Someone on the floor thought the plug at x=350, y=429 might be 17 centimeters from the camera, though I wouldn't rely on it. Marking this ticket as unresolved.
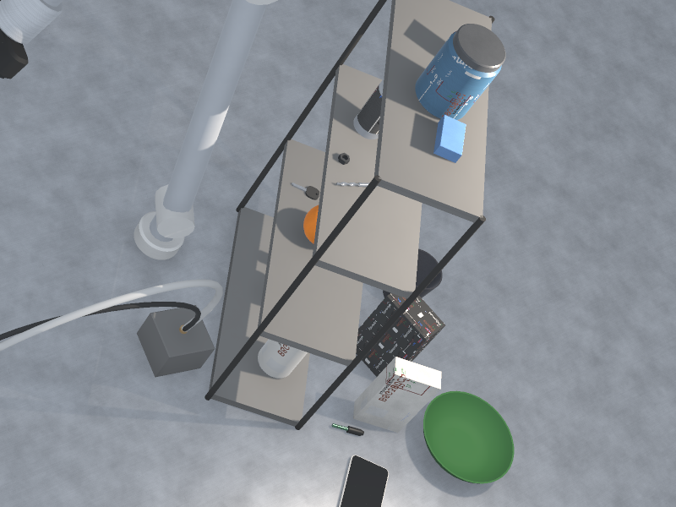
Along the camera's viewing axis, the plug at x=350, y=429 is 290 centimeters out.
